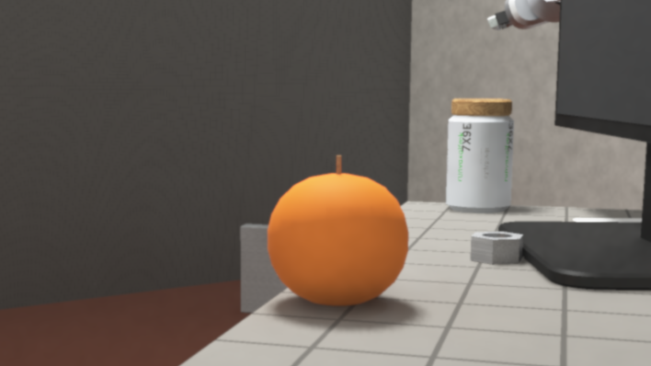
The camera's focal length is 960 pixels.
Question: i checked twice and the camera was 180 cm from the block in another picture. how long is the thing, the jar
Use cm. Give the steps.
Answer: Depth ~ 88.2 cm
Endpoints: (478, 213), (481, 99)
Size in the image = sqrt((481 - 478)**2 + (213 - 99)**2) = 114 px
Actual size = depth * size in the image / focal length = 88.2 * 114 / 960 = 10.5 cm
